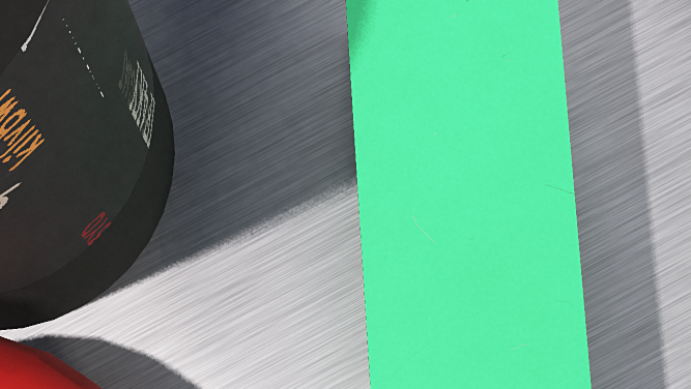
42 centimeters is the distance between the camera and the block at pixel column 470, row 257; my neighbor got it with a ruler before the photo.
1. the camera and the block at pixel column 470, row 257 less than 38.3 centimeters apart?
no
